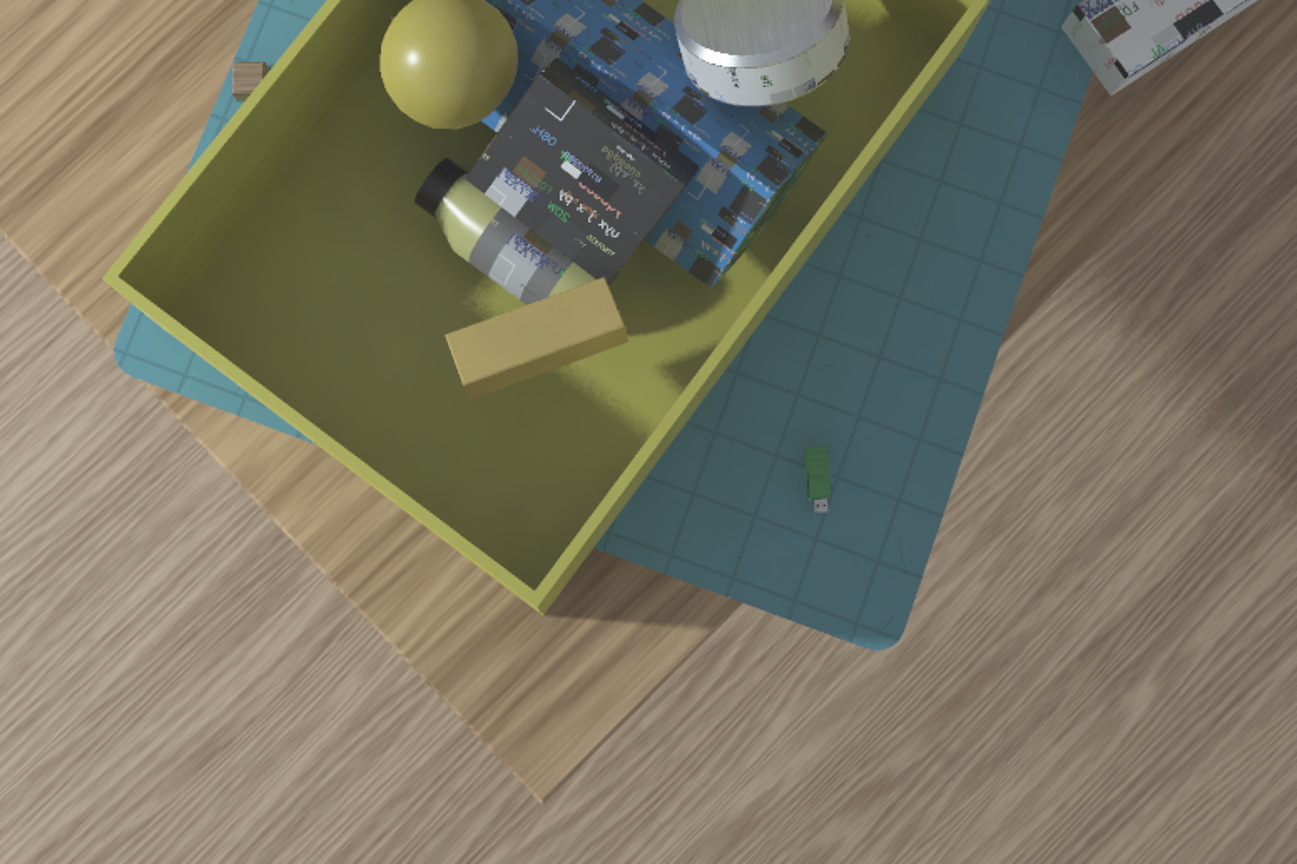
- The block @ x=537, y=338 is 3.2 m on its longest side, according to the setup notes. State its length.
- It looks closer to 3.2 in, so I'd double-check that 3.2 m.
